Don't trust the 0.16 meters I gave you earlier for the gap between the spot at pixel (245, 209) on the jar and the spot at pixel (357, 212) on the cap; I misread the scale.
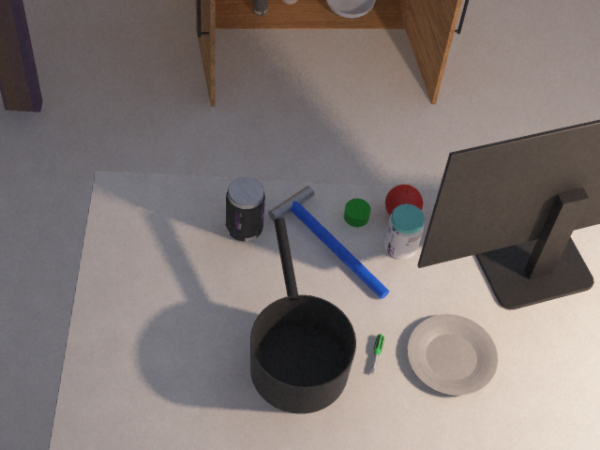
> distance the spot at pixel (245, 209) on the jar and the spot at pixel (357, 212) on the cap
Roughly 0.27 meters
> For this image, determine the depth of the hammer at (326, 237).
Roughly 2.24 meters
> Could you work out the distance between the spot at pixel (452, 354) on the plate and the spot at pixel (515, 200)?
Roughly 0.35 meters
